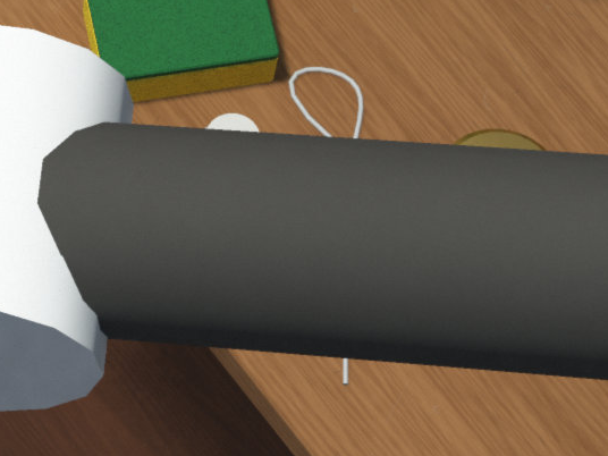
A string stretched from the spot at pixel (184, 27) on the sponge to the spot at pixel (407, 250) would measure 78 centimeters.
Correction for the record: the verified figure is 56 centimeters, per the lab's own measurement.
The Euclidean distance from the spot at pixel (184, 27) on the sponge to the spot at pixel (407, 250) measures 56 centimeters.
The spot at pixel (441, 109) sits 121 centimeters from the camera.
